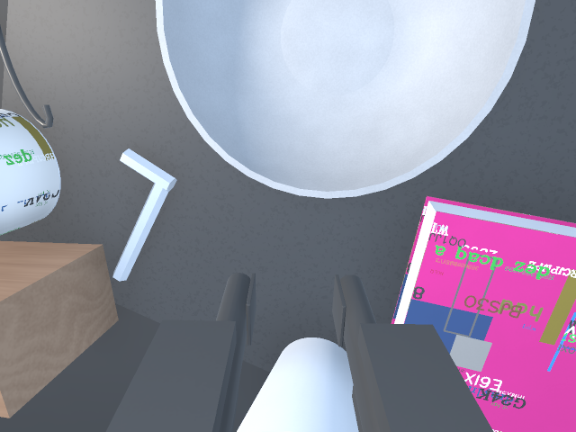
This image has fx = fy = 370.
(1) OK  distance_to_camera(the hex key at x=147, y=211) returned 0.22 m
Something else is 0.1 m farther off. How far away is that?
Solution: 0.32 m
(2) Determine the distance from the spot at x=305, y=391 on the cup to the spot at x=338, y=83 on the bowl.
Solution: 0.154 m
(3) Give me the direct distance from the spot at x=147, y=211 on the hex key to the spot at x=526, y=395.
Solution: 0.228 m
